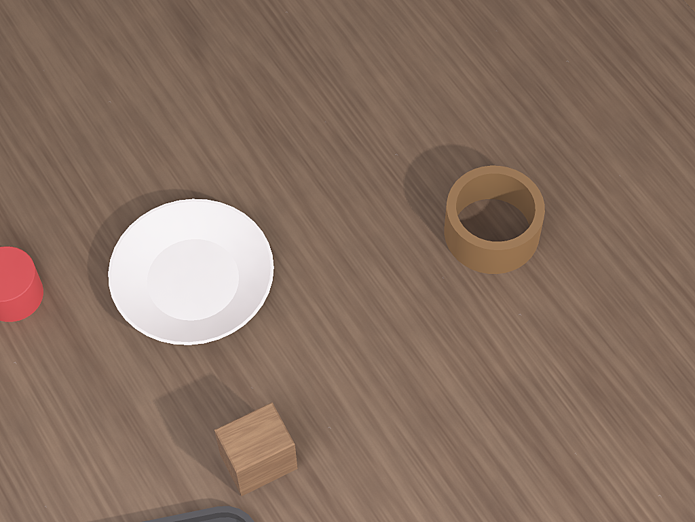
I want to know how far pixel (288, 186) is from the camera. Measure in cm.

About 148 cm.

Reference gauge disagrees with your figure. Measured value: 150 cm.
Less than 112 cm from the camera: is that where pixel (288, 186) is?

nope

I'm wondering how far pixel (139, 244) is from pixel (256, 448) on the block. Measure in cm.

Straight line: 27 cm.

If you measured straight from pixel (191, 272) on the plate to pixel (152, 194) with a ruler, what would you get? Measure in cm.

Straight line: 10 cm.

